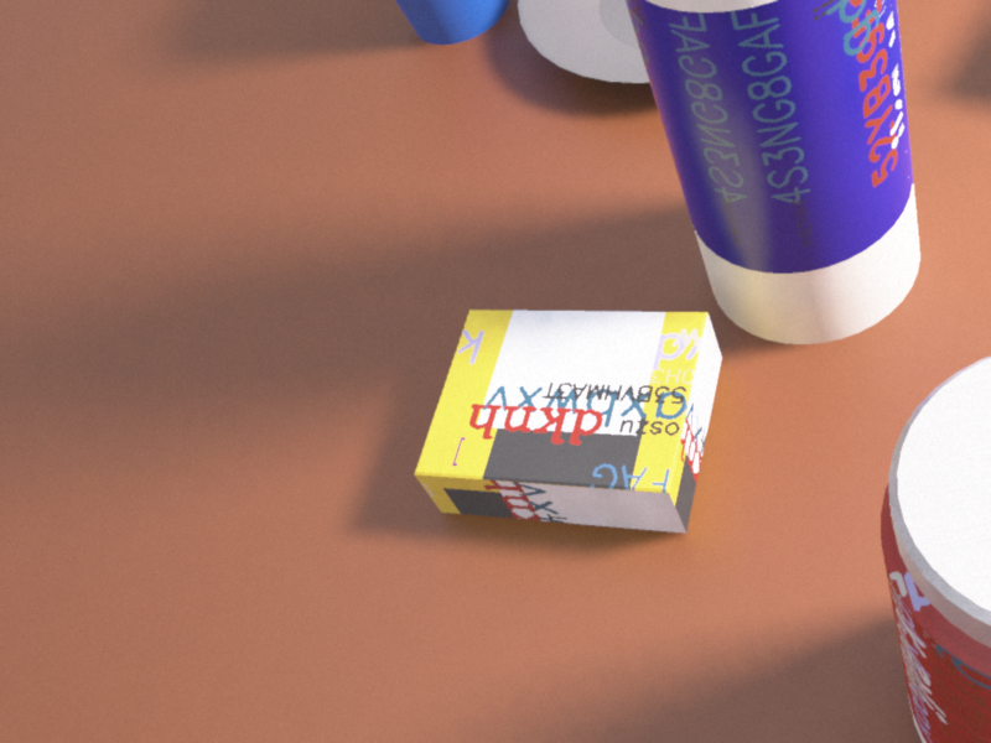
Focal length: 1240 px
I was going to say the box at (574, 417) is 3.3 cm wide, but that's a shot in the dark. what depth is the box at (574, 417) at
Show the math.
True span ~ 9.5 cm
Edge pixels: (440, 400), (708, 423)
Span in pixels = sqrt((708 - 440)**2 + (423 - 400)**2) = 269 px
Depth = focal length * true span / span in pixels = 1240 * 9.5 / 269 = 43.8 cm
